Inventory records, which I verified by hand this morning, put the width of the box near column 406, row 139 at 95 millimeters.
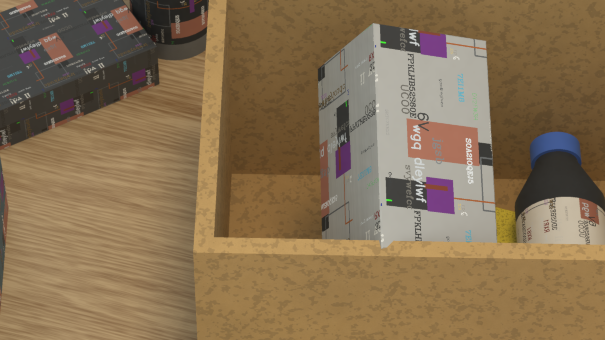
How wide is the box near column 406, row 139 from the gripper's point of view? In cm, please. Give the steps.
Physical size = 9.5 cm (as stated)
No estimate is needed, so the answer is 9.5 cm.
